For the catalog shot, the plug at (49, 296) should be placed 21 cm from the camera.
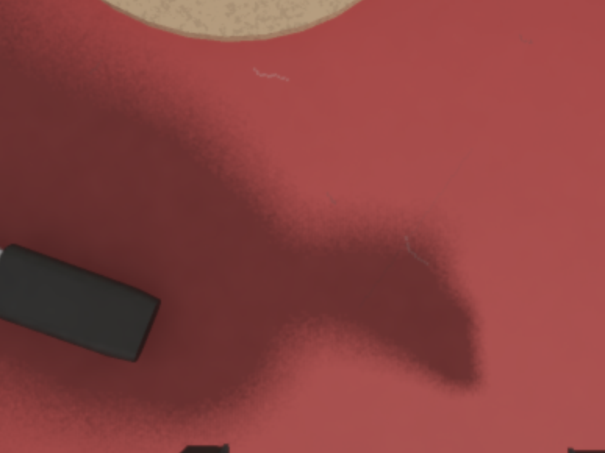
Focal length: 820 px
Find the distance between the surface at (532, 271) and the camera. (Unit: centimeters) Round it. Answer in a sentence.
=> The depth is 19 cm.
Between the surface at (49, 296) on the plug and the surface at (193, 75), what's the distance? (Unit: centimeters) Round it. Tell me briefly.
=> ~6 cm
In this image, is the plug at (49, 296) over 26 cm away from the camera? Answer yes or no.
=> No.
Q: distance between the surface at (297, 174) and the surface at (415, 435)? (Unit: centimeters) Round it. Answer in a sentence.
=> It comes to 7 cm.
